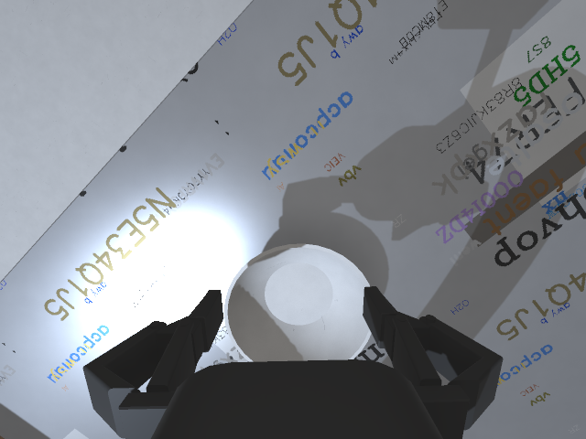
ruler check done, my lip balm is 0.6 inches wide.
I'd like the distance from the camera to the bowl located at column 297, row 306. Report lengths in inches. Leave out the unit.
8.9

